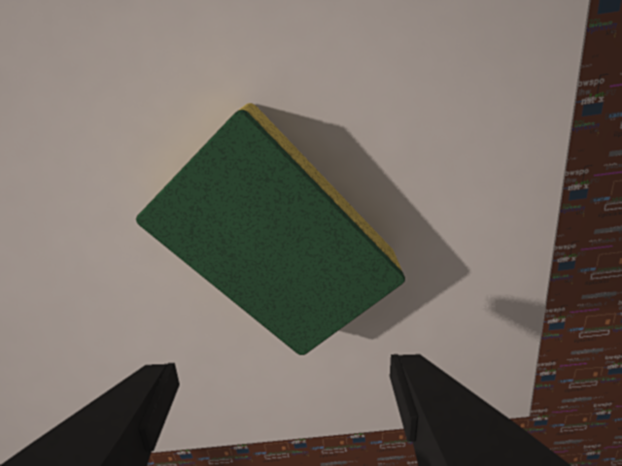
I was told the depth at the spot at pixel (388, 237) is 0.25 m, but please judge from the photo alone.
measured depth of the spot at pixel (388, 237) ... 0.213 m
